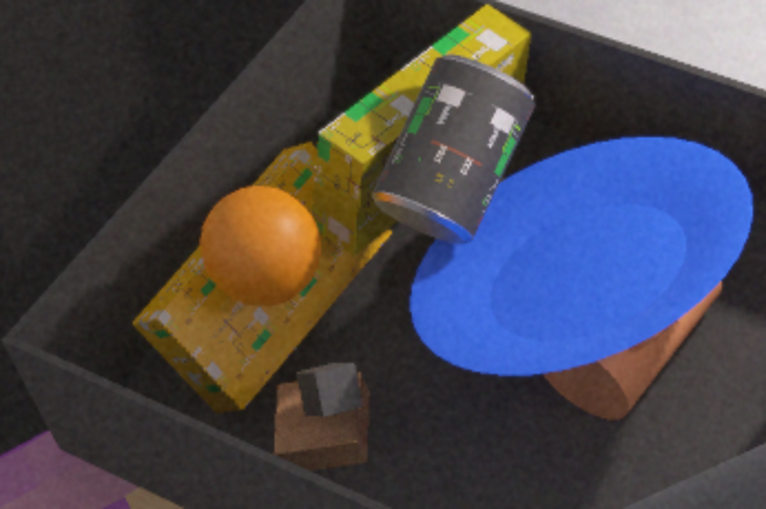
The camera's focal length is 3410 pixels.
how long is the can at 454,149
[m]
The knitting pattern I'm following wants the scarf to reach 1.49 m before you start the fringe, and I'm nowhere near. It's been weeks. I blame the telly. 0.12 m
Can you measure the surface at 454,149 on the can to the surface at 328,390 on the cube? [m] 0.18 m
